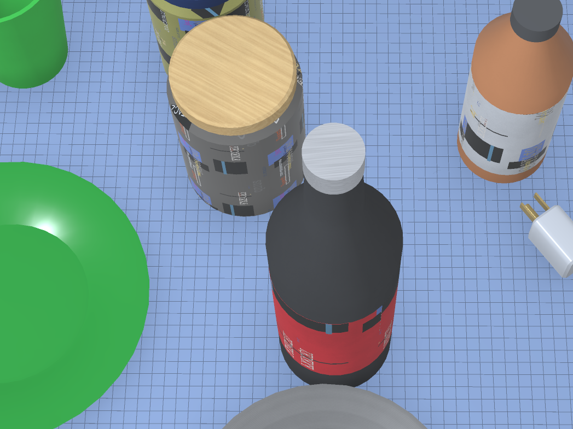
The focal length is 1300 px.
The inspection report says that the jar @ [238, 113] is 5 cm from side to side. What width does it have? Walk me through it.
Real size = 5.0 cm (as stated)
No estimate is needed, so the answer is 5.0 cm.
